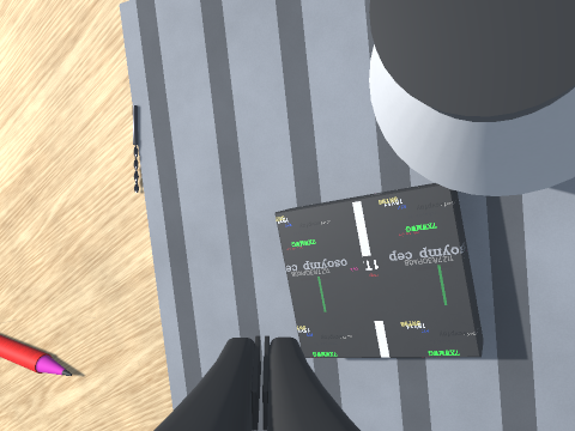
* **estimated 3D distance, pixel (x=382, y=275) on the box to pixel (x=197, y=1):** 19.9 centimeters.
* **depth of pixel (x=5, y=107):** 37.2 centimeters.
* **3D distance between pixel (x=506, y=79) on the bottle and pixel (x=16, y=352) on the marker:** 43.6 centimeters.
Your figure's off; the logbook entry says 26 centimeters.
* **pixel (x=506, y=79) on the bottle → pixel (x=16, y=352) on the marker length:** 26 centimeters.
